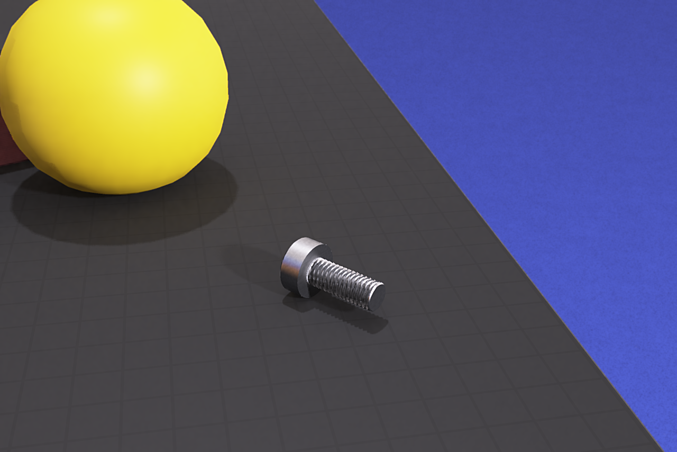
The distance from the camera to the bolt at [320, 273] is 8.5 in.
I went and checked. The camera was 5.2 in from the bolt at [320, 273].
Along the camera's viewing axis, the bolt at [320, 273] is 5.2 in out.
